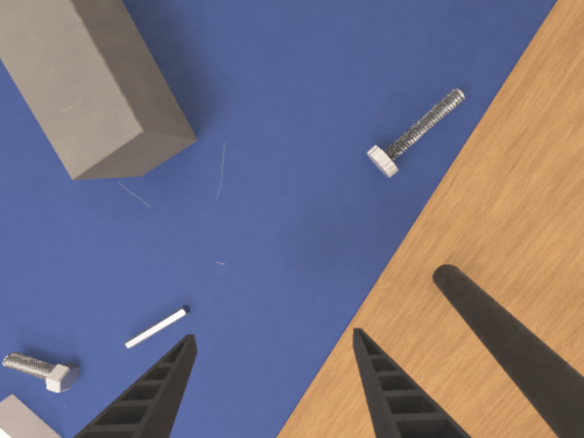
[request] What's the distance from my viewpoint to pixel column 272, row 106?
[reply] about 16.5 cm
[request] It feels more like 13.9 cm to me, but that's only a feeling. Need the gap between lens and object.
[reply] about 16.5 cm
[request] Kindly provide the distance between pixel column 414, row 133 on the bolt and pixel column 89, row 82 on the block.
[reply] about 16.2 cm
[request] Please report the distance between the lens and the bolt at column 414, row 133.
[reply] about 14.3 cm
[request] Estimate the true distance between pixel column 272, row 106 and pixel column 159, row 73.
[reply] about 7.4 cm
